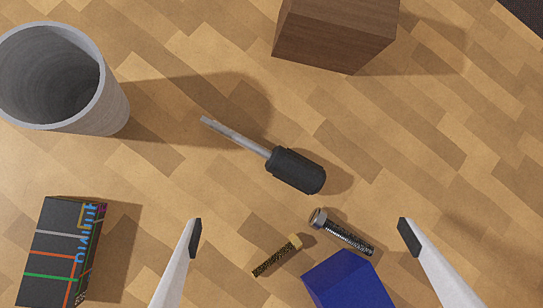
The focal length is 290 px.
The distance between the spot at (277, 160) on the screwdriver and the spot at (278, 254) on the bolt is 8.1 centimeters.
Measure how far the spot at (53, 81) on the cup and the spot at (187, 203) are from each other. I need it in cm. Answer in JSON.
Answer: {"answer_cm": 13.6}
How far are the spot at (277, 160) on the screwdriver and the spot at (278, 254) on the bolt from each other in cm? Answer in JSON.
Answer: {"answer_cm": 8.1}
